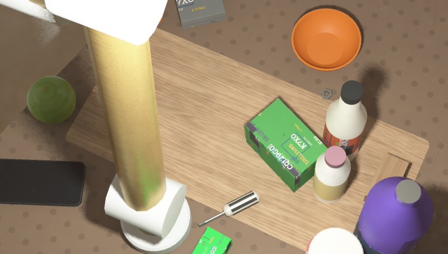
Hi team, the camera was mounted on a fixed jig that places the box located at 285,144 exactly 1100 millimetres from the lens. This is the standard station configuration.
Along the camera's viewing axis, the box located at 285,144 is 1100 millimetres out.
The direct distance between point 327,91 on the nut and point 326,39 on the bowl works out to 87 millimetres.
